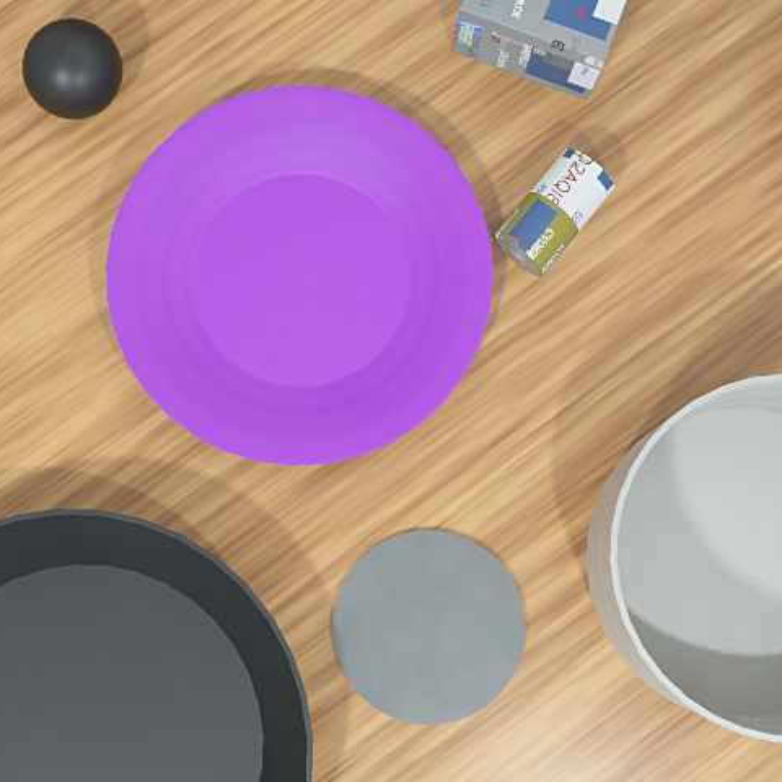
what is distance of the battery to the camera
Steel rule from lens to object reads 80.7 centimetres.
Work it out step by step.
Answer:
Distance = 80.7 cm (as stated)
There's nothing to calculate: the depth is 80.7 cm.
